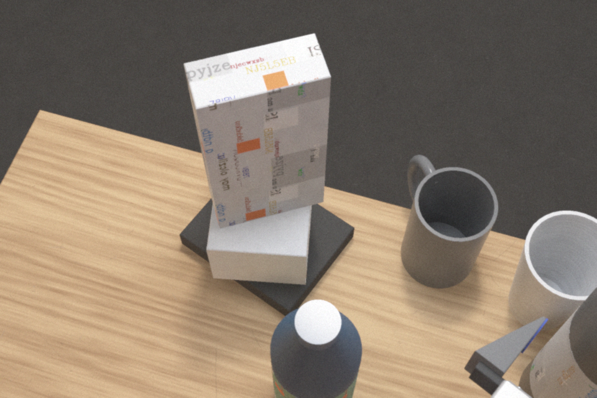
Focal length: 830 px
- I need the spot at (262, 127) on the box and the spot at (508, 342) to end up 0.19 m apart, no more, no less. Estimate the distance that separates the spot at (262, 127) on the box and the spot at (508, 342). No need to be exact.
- 0.21 m
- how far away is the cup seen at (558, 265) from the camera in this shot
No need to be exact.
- 0.73 m
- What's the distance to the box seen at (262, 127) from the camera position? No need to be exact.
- 0.57 m
